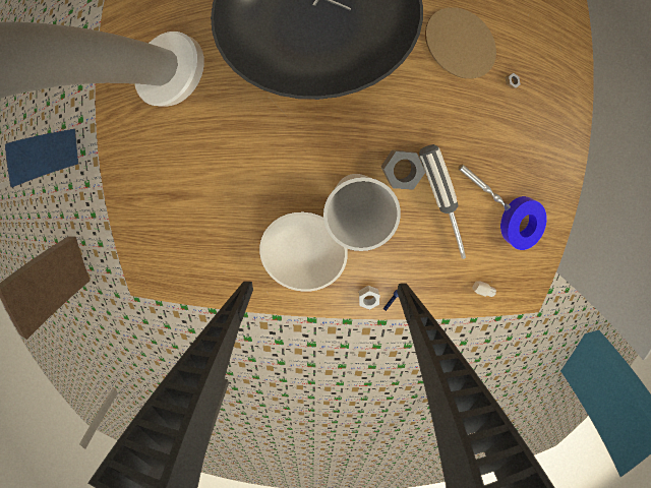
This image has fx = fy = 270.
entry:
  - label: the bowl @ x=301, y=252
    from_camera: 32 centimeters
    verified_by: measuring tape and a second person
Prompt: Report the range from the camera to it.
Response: 32 centimeters

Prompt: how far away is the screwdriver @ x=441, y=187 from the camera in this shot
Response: 26 centimeters

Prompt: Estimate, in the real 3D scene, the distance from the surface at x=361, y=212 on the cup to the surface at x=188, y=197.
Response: 21 centimeters

